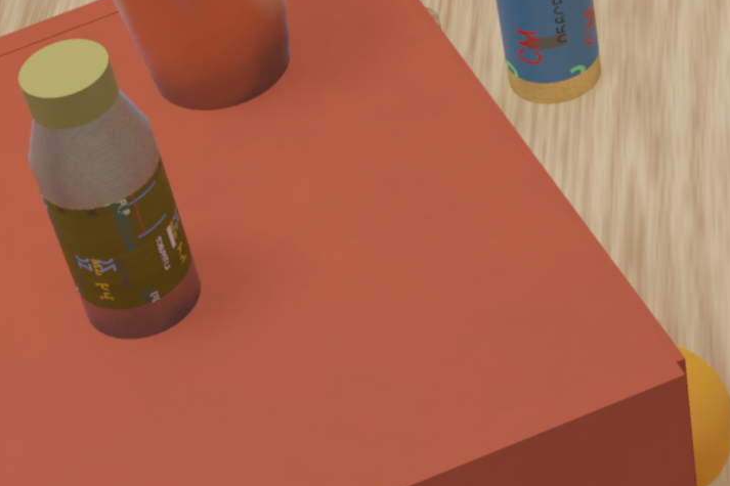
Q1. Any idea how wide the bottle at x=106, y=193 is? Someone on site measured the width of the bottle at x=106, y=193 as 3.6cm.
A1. 3.6cm

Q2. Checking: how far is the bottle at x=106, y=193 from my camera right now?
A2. 57.8cm

